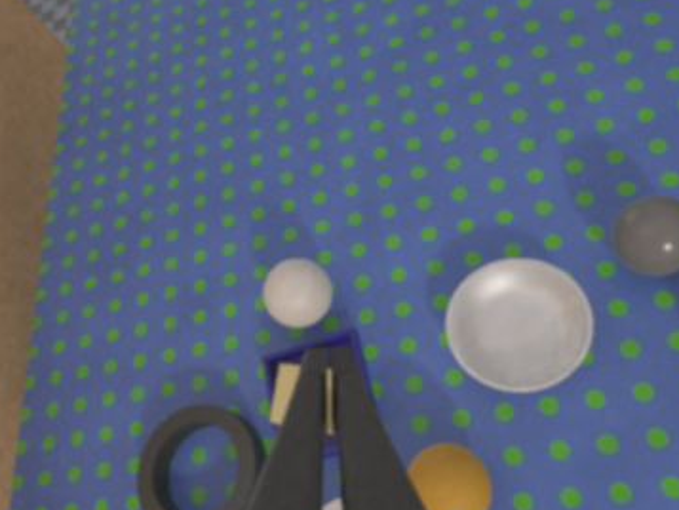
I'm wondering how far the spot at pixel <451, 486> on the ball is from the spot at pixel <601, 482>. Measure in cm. 10.8
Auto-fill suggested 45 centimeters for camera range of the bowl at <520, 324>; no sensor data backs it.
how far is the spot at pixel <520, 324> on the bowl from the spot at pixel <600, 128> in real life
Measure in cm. 18.3
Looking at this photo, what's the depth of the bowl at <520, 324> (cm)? 44.4
